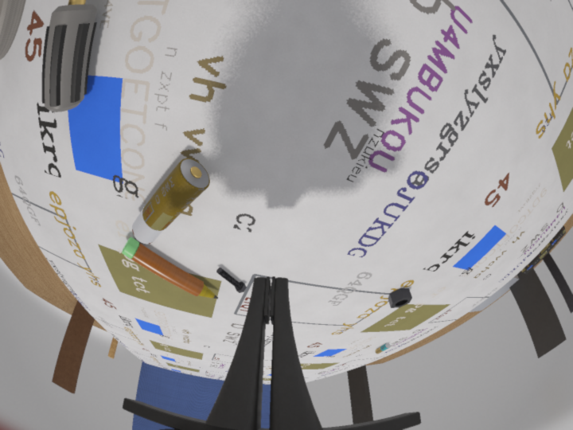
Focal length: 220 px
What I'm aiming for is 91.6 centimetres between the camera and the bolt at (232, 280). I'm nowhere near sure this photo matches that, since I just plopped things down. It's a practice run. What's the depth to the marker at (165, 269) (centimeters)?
16.9
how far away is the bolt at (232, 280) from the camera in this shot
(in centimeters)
18.9
